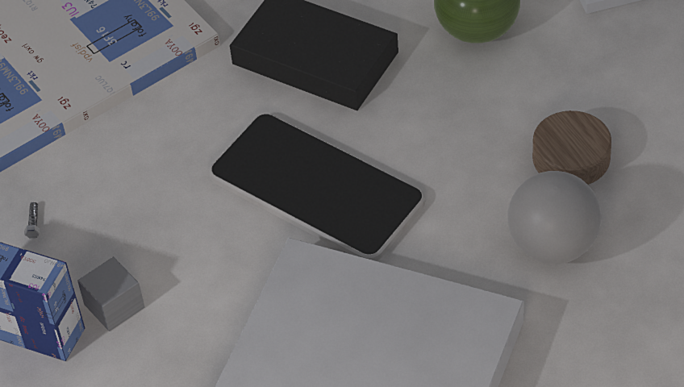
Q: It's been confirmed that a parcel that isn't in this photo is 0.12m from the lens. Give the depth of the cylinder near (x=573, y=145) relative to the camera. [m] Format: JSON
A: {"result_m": 1.34}
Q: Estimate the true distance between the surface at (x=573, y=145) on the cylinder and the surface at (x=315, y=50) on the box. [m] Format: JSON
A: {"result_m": 0.2}
